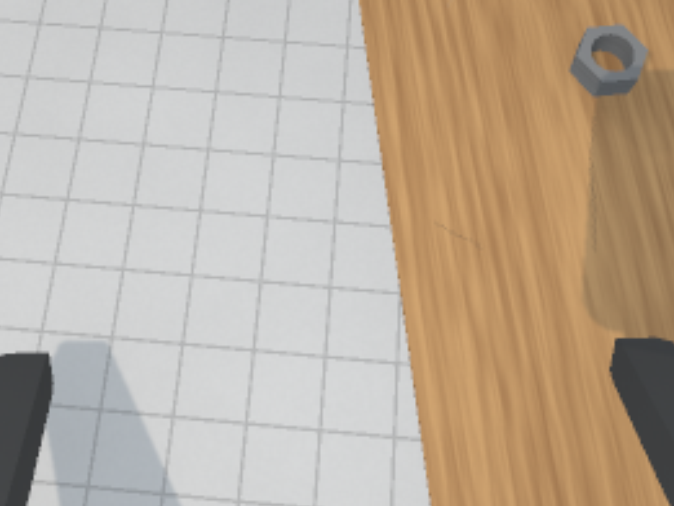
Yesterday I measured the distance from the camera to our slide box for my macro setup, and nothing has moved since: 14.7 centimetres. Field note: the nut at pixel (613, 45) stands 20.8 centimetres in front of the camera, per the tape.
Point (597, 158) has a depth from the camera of 20.3 centimetres.
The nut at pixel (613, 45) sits 20.8 centimetres from the camera.
